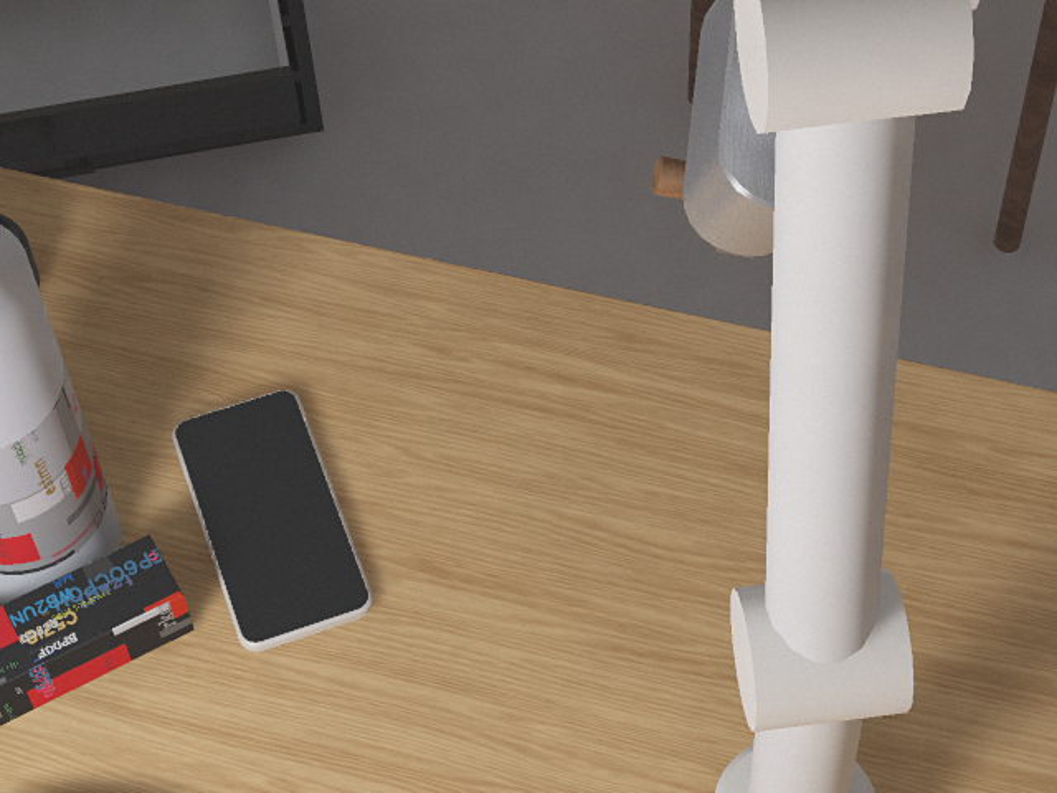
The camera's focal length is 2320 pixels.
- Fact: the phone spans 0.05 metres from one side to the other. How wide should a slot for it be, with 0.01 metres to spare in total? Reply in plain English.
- Going by the figure you gave, it's 0.06 metres.
